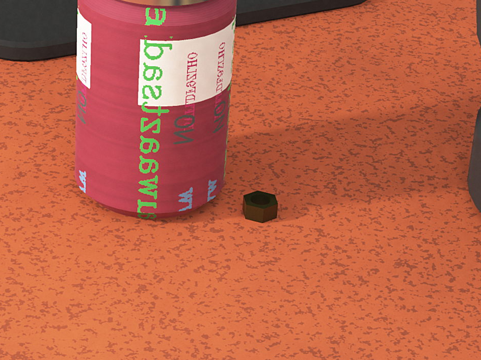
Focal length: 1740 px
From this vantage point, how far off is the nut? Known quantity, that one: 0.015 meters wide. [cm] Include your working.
Actual span: about 1.5 cm (given)
Edges: (242, 205), (277, 208)
Span in pixels = sqrt((277 - 242)^2 + (208 - 205)^2) = 35 px
Distance = focal length * actual span / span in pixels = 1740 * 1.5 / 35 = 74.6 cm
